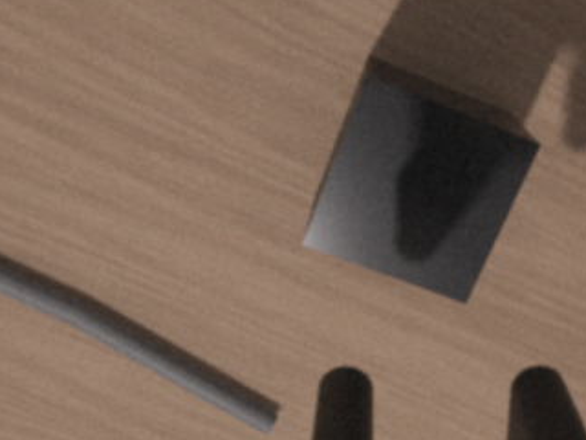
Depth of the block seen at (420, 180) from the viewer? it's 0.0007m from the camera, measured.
0.0007m can't be right. It looks like about 0.143m.

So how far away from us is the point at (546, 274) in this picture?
About 0.183m.

